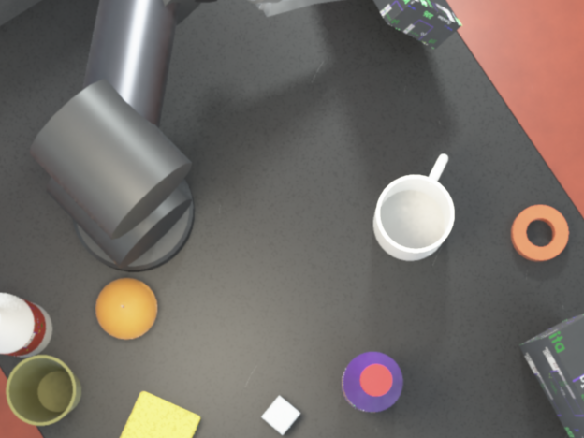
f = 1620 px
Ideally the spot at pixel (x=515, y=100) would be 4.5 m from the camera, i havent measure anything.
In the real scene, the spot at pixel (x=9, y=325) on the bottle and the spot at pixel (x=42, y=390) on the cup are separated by 0.18 m, point to point.
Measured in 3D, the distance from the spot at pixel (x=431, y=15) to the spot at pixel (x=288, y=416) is 0.45 m.
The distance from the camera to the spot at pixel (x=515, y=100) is 2.66 m.
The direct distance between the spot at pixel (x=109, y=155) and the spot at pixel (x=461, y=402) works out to 0.54 m.
